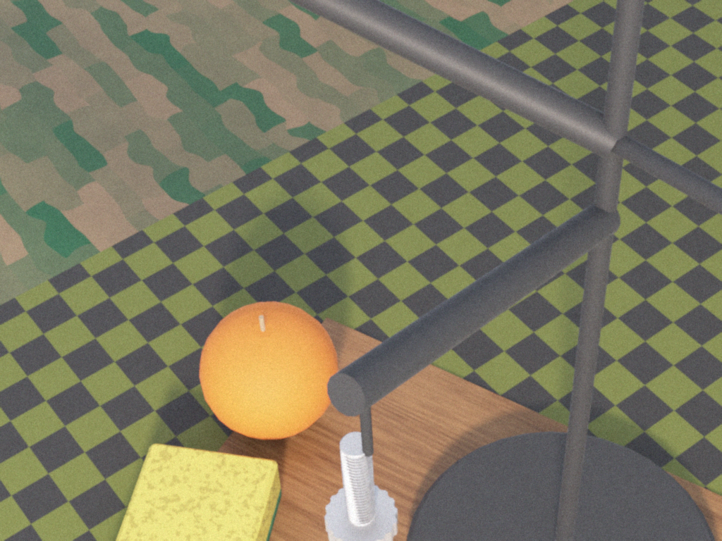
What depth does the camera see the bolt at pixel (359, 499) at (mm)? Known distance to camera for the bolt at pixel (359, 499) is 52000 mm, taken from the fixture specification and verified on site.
I think there's been a mix-up: it looks like 442 mm, not 52000 mm.
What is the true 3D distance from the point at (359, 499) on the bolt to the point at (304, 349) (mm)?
286 mm
